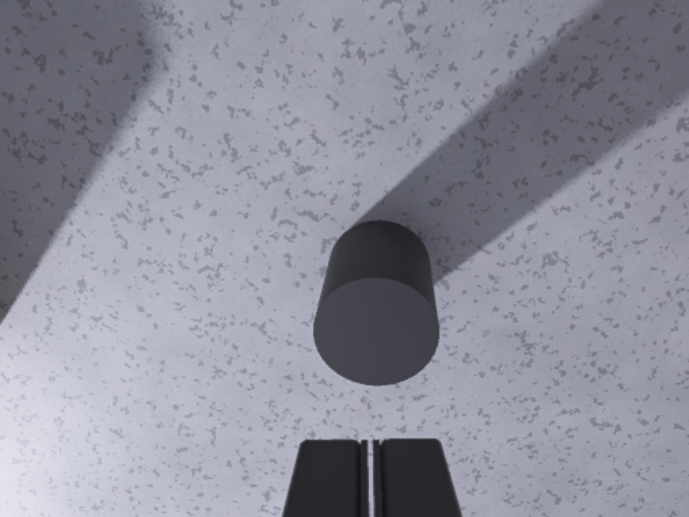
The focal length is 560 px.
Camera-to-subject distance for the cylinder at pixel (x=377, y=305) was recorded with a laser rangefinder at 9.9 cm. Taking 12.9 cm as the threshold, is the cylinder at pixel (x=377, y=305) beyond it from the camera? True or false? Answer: False
